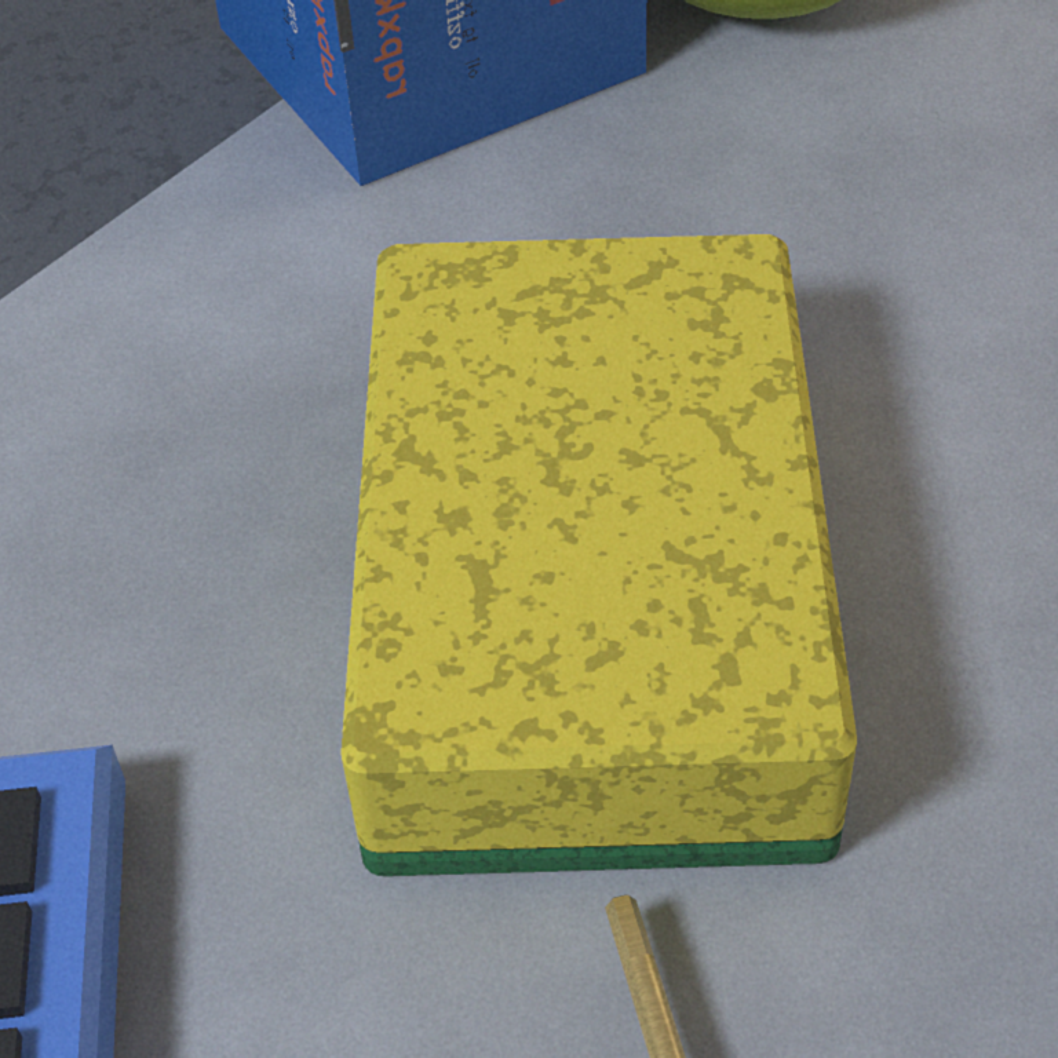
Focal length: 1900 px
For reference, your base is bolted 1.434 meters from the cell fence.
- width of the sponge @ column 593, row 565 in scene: 0.071 meters
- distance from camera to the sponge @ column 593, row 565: 0.284 meters
